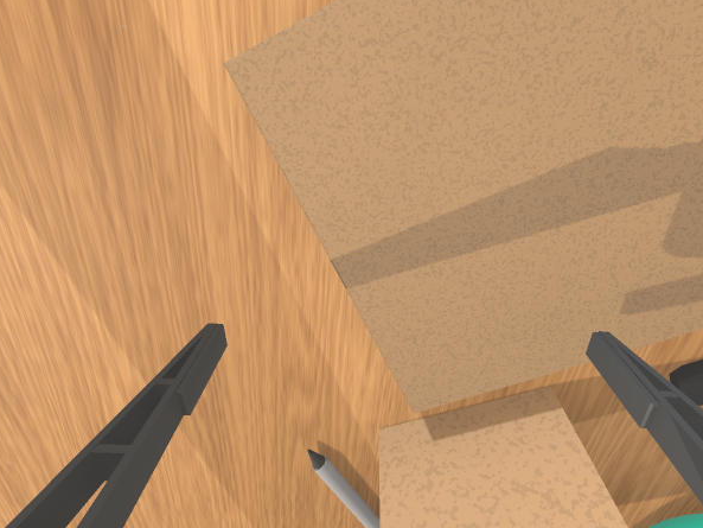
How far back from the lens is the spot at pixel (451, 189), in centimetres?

10.6

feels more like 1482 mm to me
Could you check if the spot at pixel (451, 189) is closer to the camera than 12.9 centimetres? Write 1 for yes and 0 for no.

1

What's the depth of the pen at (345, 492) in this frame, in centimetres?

21

